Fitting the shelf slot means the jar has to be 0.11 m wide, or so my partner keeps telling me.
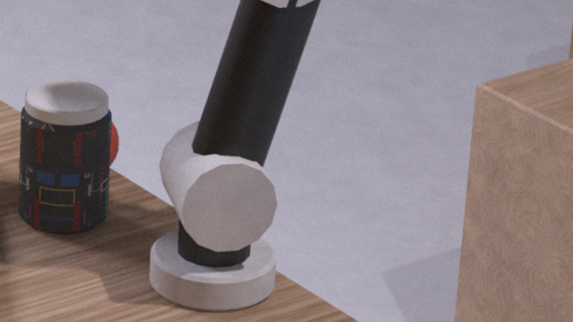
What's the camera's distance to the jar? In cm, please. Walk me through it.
True span ≈ 8.8 cm
Edge pixels: (20, 155), (110, 158)
Apparent span = √((110 - 20)² + (158 - 155)²) = 90 px
Focal length ≈ 2900 px
Distance from the camera = focal length × true span / apparent span = 2900 × 8.8 / 90 = 283.6 cm
